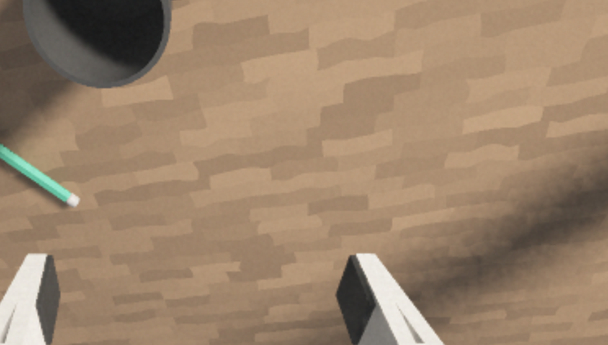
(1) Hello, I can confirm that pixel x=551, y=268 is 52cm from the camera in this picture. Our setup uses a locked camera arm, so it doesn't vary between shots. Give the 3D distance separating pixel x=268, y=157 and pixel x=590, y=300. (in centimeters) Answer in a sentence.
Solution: It comes to 35.2cm.
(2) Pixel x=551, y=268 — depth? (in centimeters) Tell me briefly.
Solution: Based on your figure, 52cm.
